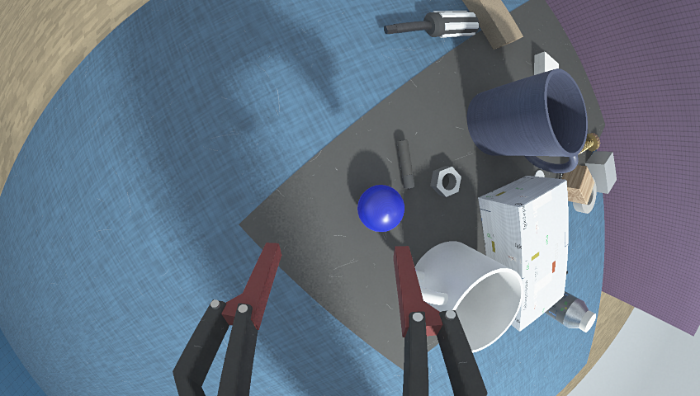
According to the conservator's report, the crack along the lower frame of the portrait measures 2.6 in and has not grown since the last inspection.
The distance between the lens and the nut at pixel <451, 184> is 9 in.
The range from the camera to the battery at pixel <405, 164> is 9 in.
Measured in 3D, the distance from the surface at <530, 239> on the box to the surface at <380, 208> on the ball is 6 in.
